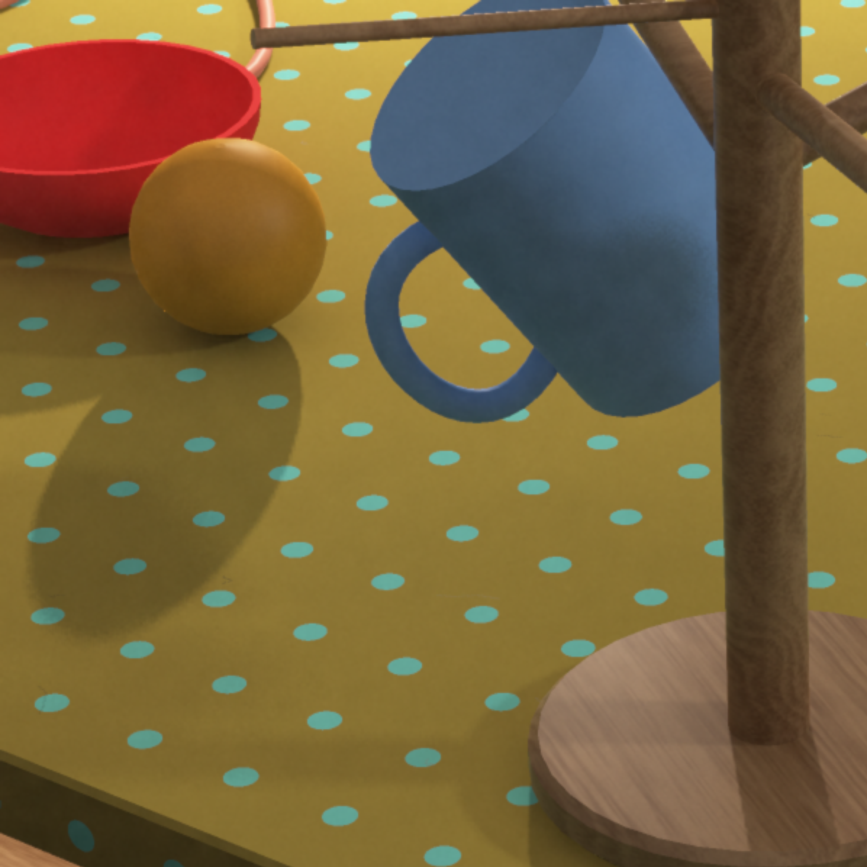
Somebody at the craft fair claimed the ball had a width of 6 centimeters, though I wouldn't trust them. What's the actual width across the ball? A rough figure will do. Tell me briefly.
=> Looks like 7 centimeters.
